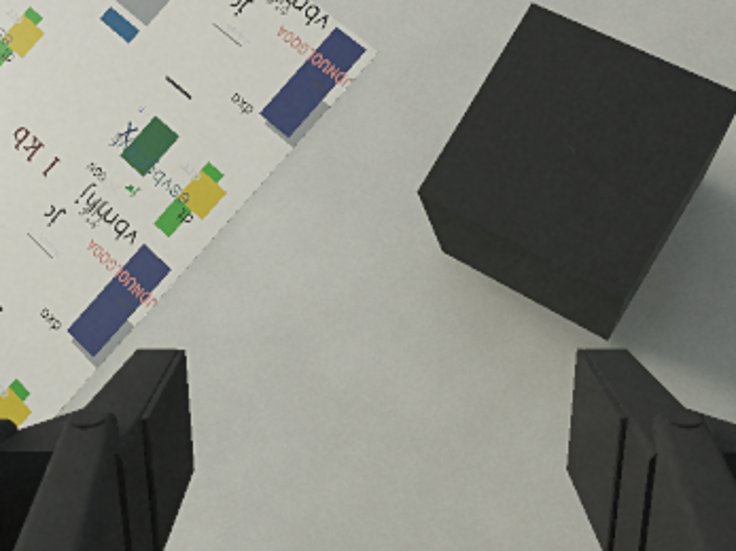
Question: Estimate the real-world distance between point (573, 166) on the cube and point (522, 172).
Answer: 1.1 cm

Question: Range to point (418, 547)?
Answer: 22.7 cm

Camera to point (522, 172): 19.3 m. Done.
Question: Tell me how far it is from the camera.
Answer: 19.3 m can't be right. It looks like about 19.3 cm.

